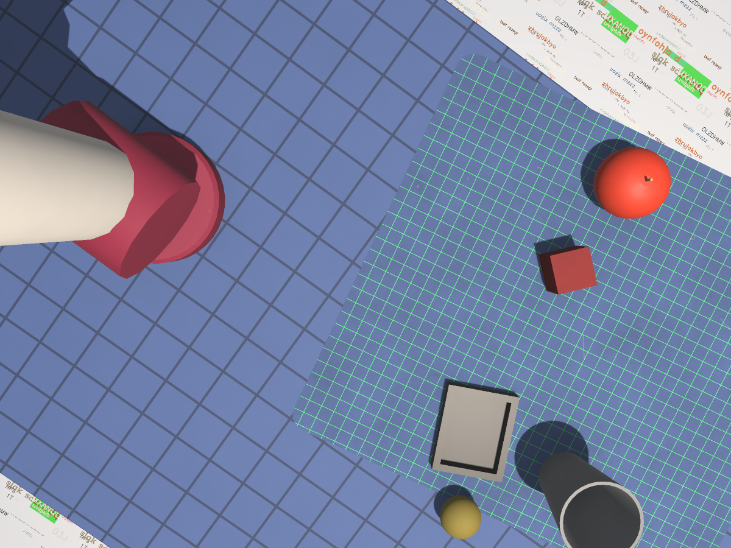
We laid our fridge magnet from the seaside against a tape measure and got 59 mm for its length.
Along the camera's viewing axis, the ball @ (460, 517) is 628 mm out.
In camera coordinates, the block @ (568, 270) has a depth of 613 mm.
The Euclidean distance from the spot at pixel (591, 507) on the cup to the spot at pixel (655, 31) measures 1242 mm.
